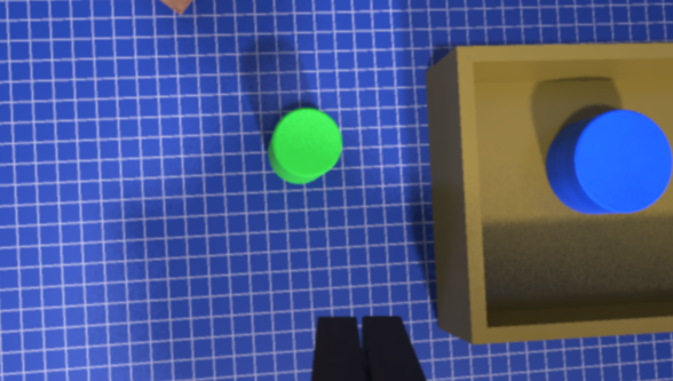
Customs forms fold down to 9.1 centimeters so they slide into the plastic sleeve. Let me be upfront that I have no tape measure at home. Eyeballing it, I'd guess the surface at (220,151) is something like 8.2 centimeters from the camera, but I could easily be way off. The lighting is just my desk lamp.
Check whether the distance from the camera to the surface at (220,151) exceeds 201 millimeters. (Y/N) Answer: Y
